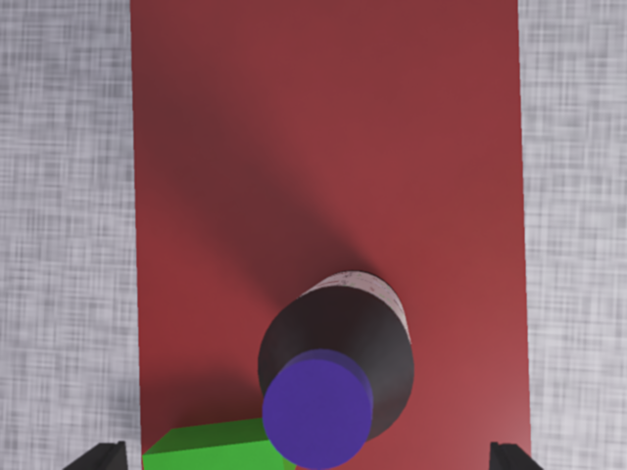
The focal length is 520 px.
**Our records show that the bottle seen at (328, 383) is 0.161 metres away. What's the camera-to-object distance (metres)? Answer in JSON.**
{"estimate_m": 0.161}

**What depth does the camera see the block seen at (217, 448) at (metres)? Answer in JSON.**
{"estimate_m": 0.315}

